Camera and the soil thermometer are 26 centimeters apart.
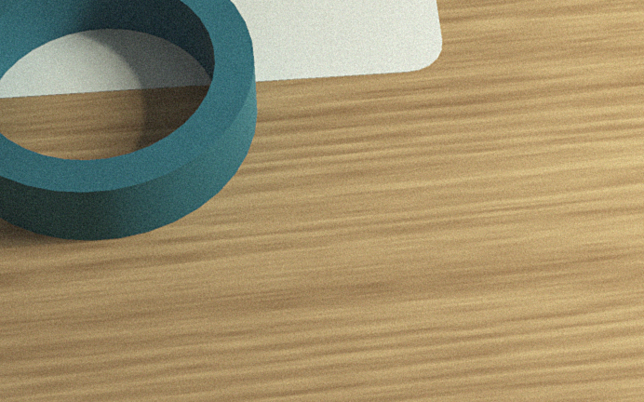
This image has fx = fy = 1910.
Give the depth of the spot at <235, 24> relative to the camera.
About 60.4 centimeters.
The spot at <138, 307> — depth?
About 56.7 centimeters.
